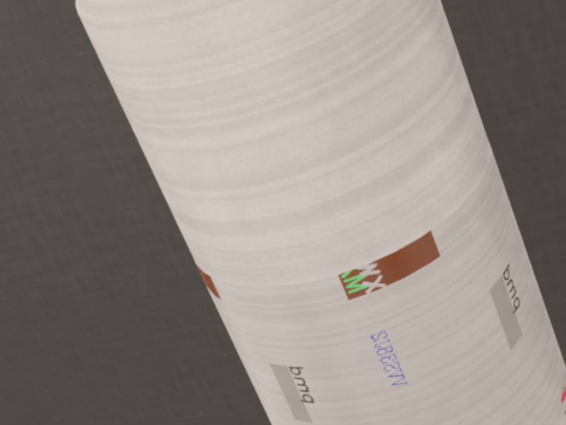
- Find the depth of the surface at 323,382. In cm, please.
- 36 cm
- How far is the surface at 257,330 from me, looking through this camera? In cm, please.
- 36.2 cm
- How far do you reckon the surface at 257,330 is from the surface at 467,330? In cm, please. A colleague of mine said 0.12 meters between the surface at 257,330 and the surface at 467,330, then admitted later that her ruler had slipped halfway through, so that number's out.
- 5.5 cm
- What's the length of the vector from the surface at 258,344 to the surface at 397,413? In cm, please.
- 4.1 cm
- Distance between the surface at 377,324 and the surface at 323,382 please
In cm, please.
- 2.4 cm
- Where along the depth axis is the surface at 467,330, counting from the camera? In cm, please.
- 35.7 cm
